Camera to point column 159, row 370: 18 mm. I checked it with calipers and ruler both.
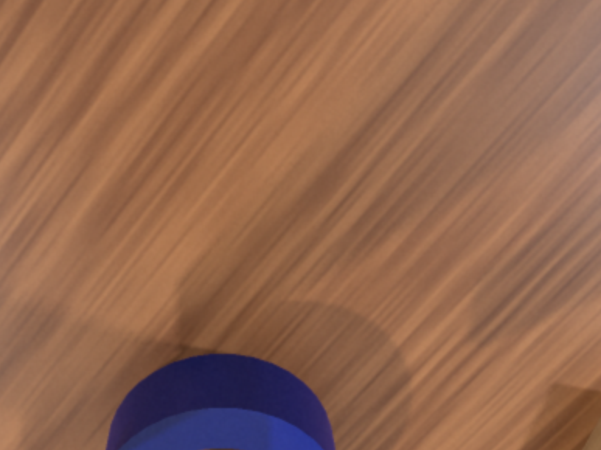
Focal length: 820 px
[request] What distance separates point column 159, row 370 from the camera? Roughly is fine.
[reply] It looks closer to 18 centimetres, so I'd double-check that 18 mm.
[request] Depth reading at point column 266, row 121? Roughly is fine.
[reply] Approximately 16 centimetres.
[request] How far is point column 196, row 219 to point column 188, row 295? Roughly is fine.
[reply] roughly 2 centimetres
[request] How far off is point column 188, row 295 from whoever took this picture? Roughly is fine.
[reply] Looks like 17 centimetres.
